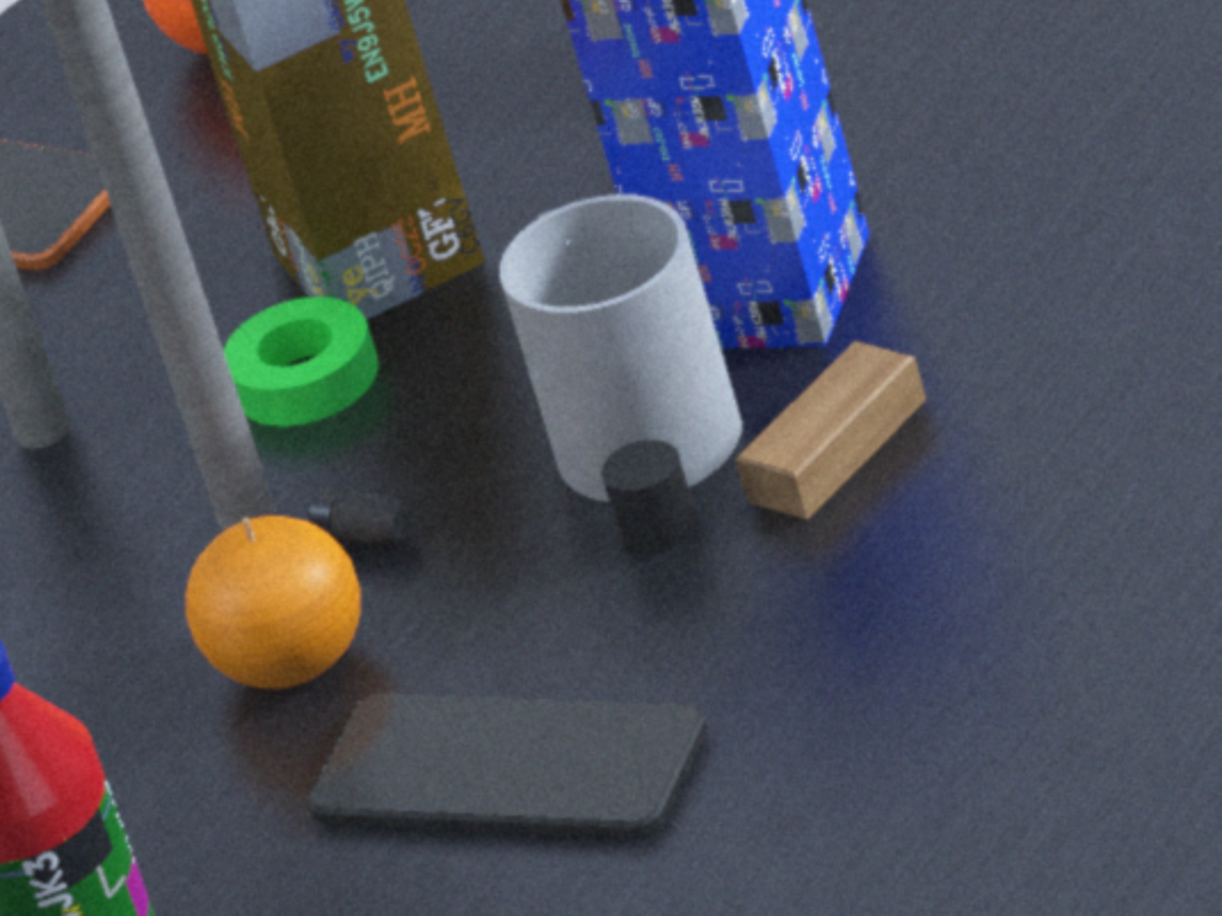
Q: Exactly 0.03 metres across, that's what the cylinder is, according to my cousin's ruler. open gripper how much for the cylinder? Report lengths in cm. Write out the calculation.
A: Actual size ≈ 3.0 cm (from the question)
There's nothing to calculate: the width is 3.0 cm.
